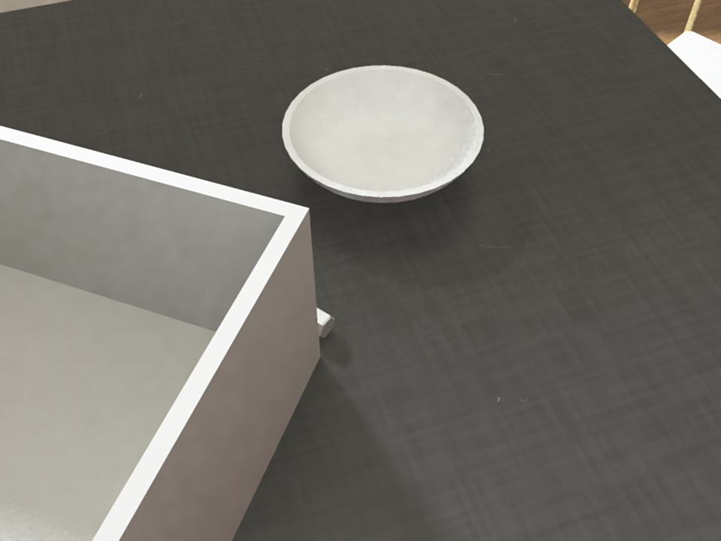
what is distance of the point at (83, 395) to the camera The point at (83, 395) sits about 0.267 m away.
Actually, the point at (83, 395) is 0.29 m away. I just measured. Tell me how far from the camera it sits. The camera is 0.29 m from the point at (83, 395).
